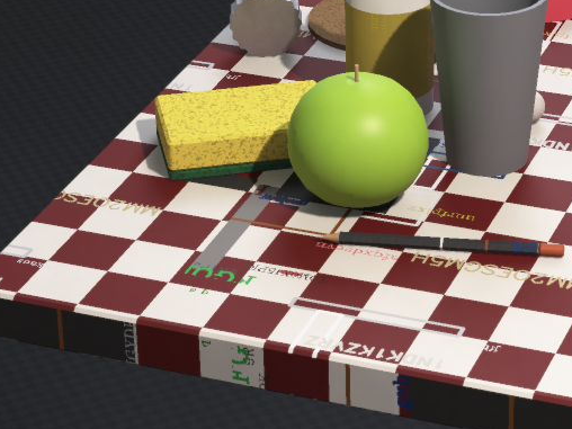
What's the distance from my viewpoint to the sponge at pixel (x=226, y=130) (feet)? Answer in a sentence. The camera sees the sponge at pixel (x=226, y=130) at a depth of 4.8 feet.
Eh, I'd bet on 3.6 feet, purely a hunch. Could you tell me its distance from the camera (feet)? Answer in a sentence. The sponge at pixel (x=226, y=130) sits 4.8 feet from the camera.
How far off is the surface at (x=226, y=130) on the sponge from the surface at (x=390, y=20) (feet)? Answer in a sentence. The direct distance between the surface at (x=226, y=130) on the sponge and the surface at (x=390, y=20) works out to 0.4 feet.
